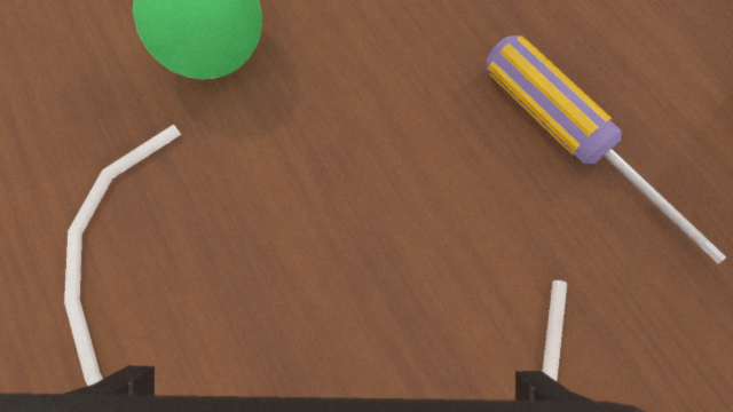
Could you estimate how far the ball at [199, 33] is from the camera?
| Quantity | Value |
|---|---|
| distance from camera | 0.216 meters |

0.216 meters.

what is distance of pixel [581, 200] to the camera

0.236 meters.

